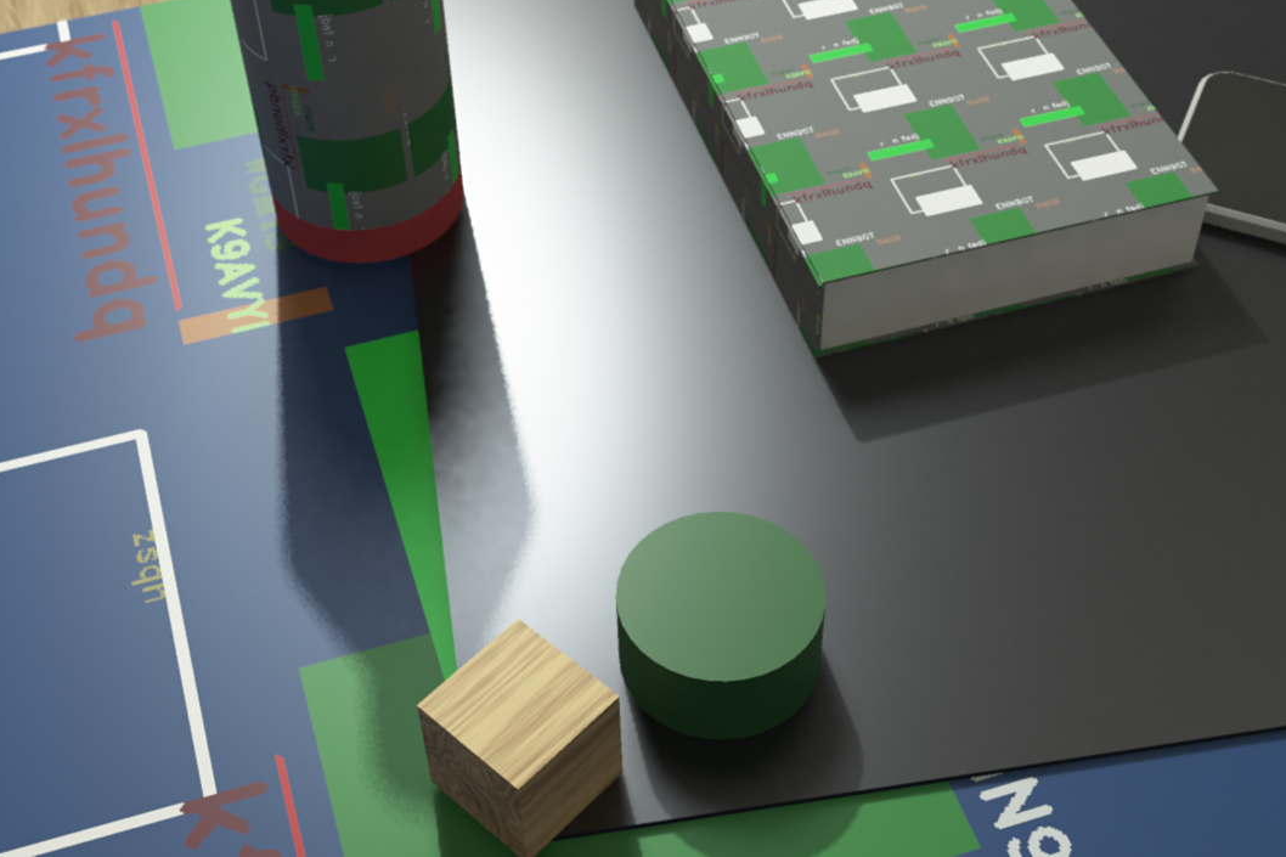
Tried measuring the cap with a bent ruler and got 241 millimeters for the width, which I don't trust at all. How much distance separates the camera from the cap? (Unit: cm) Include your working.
True span ≈ 5.4 cm
Opposite edges: (618, 625), (823, 625)
Span in pixels = 823 − 618 = 205 px
Focal length ≈ 1930 px
Depth = focal length × true span ÷ span in pixels = 1930 × 5.4 ÷ 205 = 50.8 cm
